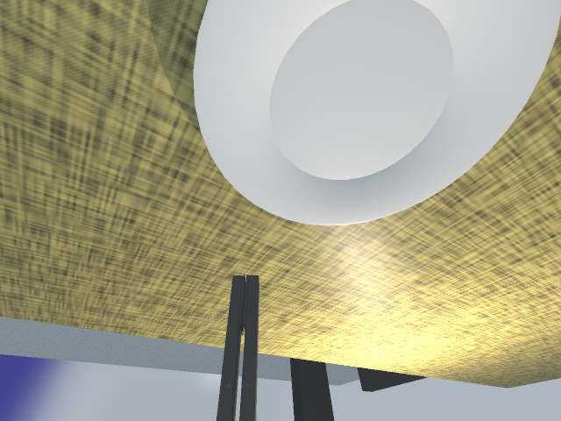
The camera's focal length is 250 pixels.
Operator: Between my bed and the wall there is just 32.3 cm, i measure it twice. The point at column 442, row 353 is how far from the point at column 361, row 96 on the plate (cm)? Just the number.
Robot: 67.6
